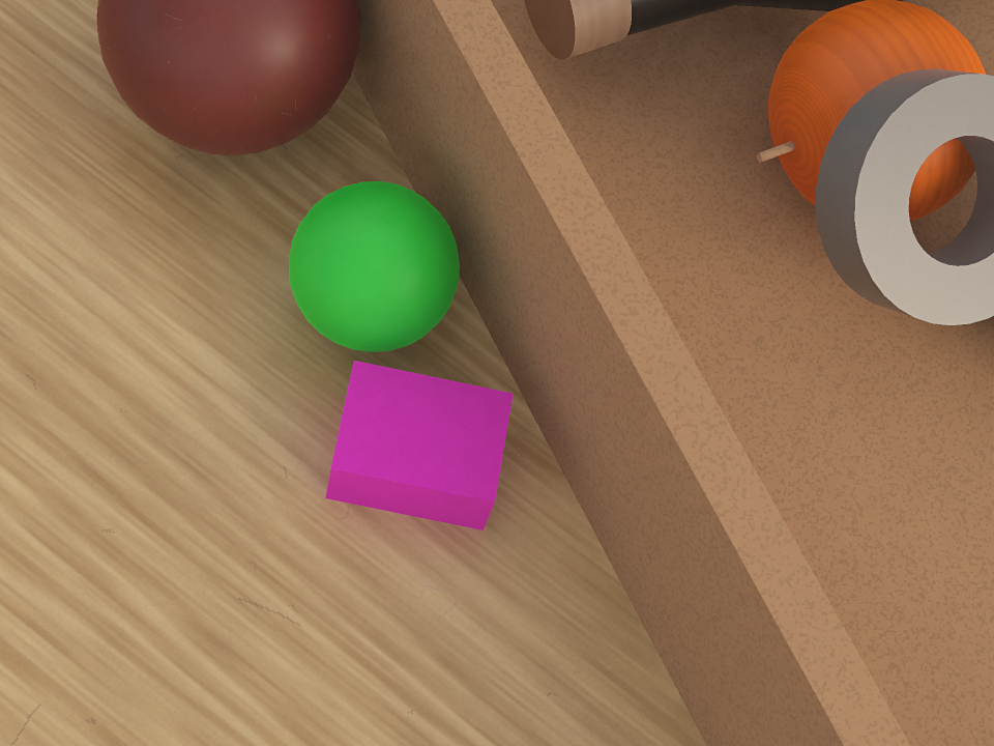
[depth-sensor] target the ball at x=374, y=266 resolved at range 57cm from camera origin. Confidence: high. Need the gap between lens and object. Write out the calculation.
Distance from the camera = 57.0 cm, as given
No estimate is needed, so the answer is 57.0 cm.
